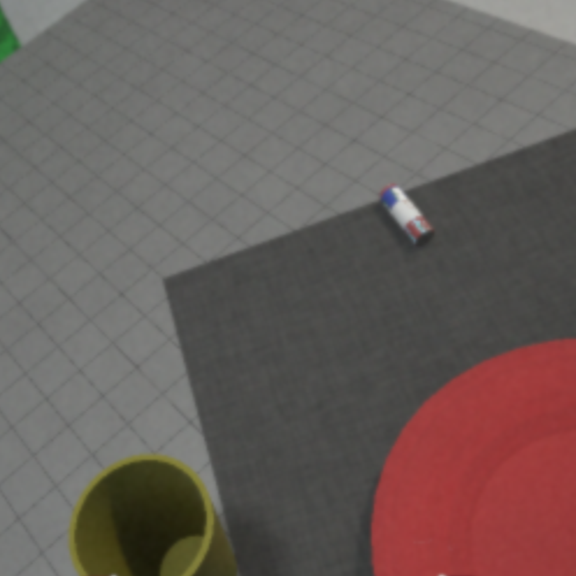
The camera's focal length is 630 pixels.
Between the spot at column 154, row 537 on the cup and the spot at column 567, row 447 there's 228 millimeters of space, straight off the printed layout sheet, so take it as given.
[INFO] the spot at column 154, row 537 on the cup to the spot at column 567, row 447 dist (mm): 228
